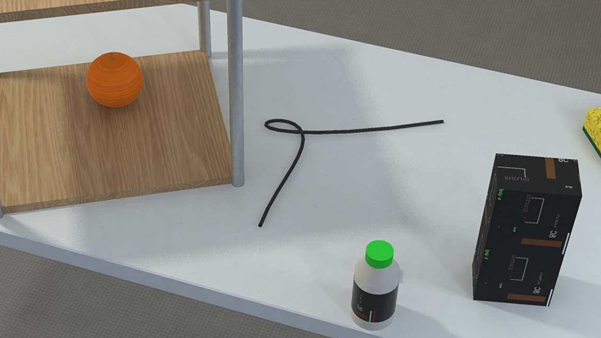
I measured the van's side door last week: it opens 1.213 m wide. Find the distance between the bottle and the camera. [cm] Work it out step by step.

Real size ≈ 4.8 cm
Edges: (353, 282), (397, 287)
Apparent size = √((397 - 353)² + (287 - 282)²) = 44 px
Focal length ≈ 1090 px
Distance = focal length · real size / apparent size = 1090 · 4.8 / 44 = 118.9 cm
